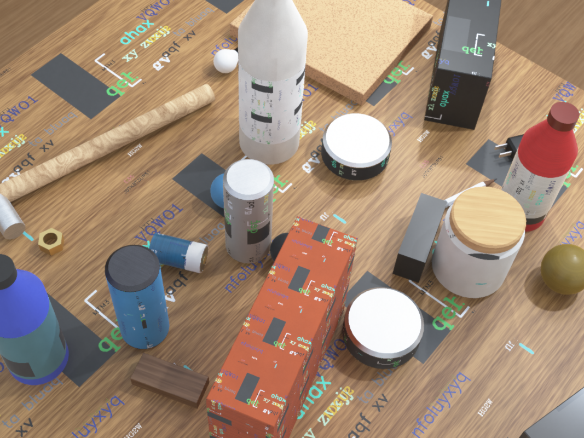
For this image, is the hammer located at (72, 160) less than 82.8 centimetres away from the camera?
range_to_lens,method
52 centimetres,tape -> Yes.
